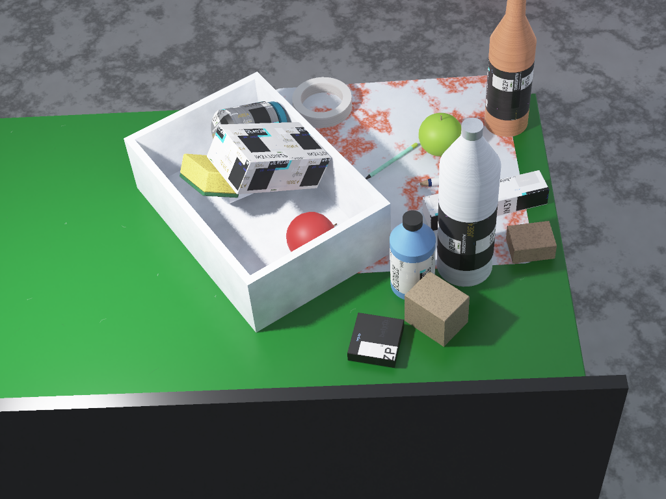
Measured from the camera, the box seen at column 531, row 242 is 1.81 metres away.
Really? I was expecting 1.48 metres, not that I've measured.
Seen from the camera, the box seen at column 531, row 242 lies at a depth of 1.81 metres.
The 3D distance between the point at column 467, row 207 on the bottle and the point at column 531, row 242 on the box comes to 0.2 metres.
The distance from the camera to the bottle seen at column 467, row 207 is 1.66 metres.
